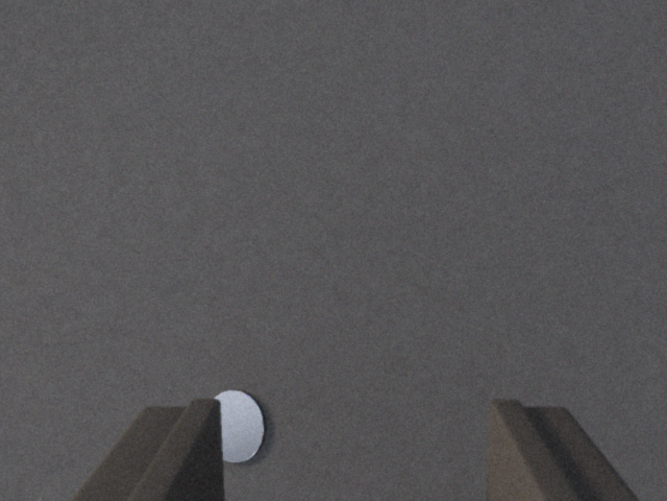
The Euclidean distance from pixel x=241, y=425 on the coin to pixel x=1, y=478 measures 10.1 centimetres.
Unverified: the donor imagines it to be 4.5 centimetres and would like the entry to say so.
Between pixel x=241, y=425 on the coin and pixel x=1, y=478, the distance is 10.1 centimetres.
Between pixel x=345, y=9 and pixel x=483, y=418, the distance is 11.4 centimetres.
